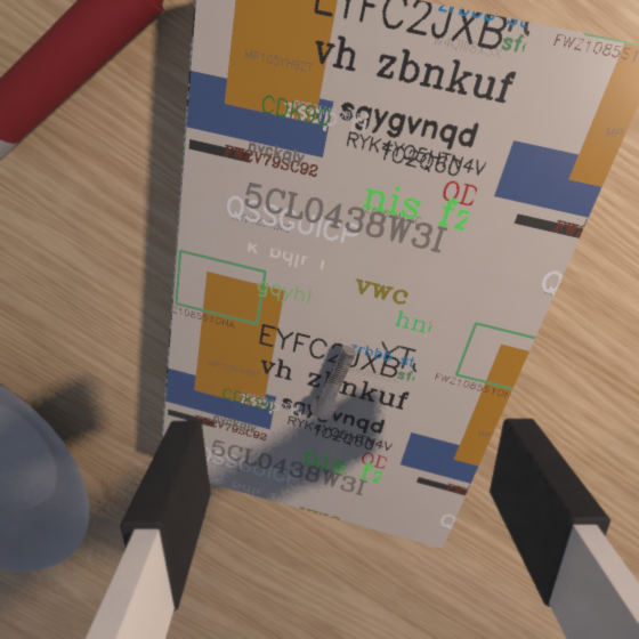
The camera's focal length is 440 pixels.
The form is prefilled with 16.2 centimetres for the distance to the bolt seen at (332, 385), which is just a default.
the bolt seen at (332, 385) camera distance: 16.4 centimetres
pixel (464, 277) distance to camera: 15 centimetres
